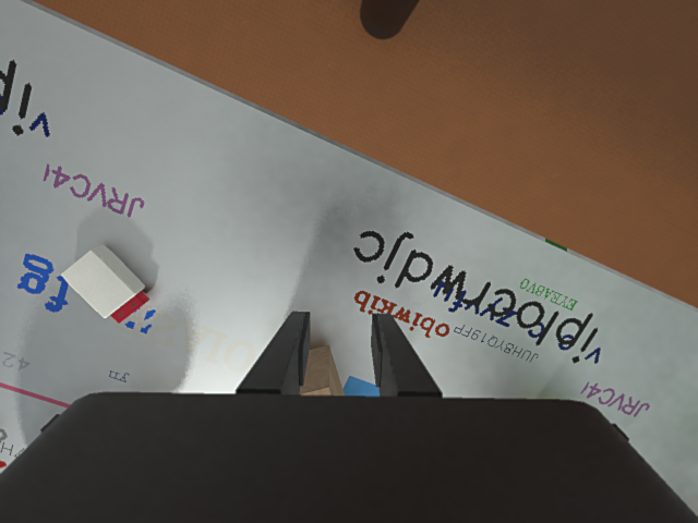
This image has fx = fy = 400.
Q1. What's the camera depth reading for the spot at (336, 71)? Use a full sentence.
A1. The range from the camera to the spot at (336, 71) is 78.5 cm.

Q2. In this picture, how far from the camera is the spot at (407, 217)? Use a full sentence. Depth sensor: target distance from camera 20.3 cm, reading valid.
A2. Along the camera's viewing axis, the spot at (407, 217) is 20.3 cm out.

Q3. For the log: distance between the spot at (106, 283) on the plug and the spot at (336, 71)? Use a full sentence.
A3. The Euclidean distance from the spot at (106, 283) on the plug to the spot at (336, 71) measures 71.4 cm.

